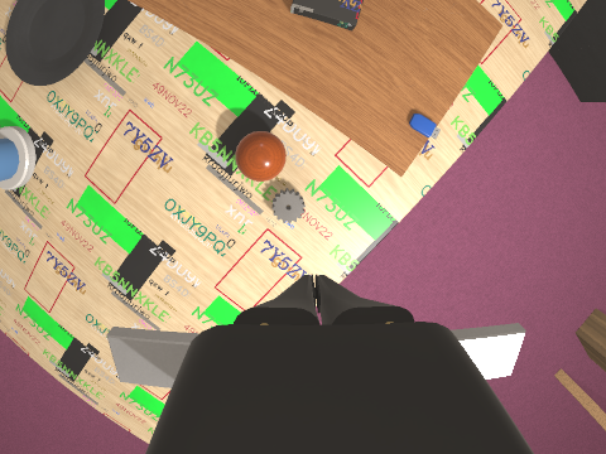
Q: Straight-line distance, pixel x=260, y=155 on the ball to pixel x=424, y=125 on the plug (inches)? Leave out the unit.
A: 8
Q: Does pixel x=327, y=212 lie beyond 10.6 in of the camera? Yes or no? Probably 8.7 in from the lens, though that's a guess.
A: yes
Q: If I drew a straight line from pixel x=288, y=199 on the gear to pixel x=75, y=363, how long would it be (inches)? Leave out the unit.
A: 17.8
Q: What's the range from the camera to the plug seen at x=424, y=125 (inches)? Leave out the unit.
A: 16.2
